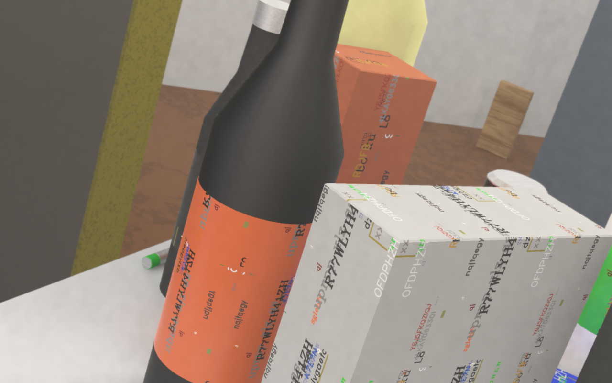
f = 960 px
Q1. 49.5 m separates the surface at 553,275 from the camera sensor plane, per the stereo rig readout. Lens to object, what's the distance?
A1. I think there's been a mix-up: it looks like 49.5 cm, not 49.5 m.

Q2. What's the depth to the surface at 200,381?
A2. Approximately 55.6 cm.

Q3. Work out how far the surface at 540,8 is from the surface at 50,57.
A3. Approximately 349.7 cm.

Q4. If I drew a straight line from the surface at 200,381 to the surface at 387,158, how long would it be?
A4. Approximately 23.1 cm.

